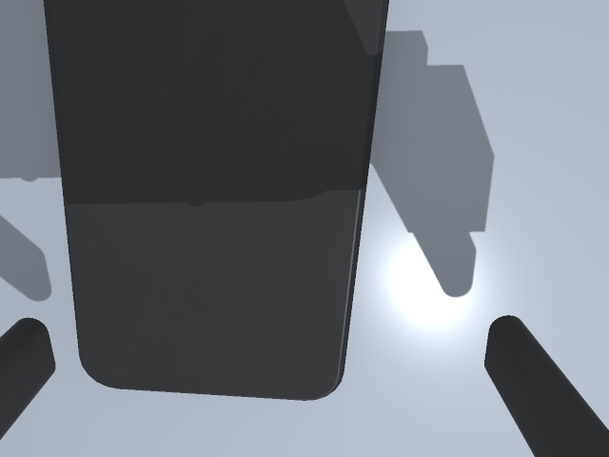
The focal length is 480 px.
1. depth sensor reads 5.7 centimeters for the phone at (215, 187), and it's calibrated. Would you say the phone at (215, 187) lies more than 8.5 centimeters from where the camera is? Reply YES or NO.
NO.
